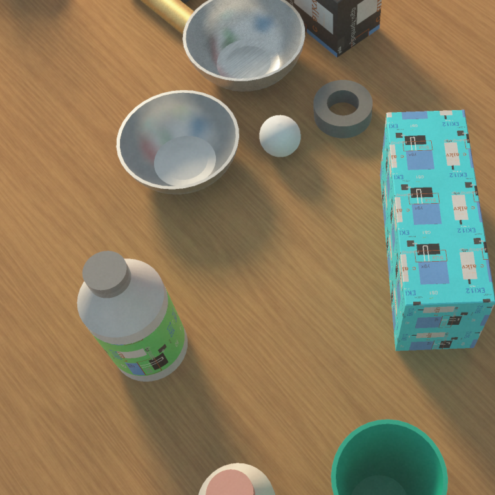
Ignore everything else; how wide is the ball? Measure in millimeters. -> ~38 millimeters
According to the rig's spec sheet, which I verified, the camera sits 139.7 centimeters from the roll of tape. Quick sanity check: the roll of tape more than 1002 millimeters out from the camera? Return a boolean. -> True
